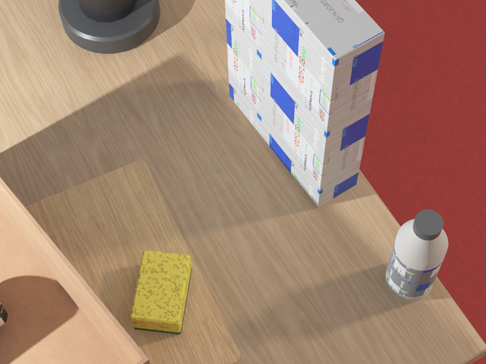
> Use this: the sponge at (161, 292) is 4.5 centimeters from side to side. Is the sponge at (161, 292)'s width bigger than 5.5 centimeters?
no
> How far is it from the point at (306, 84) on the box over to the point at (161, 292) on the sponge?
about 22.2 centimeters
